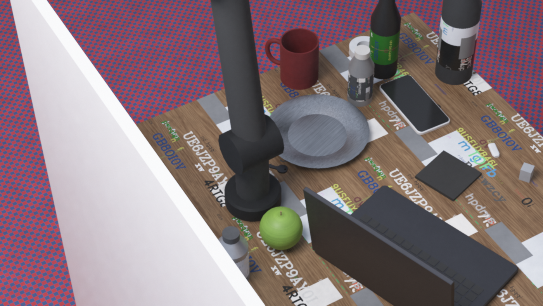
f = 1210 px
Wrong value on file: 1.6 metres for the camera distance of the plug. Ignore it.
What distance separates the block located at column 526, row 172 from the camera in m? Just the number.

2.27

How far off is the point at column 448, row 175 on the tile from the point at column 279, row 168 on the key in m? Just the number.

0.32

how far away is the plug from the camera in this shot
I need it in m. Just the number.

2.34

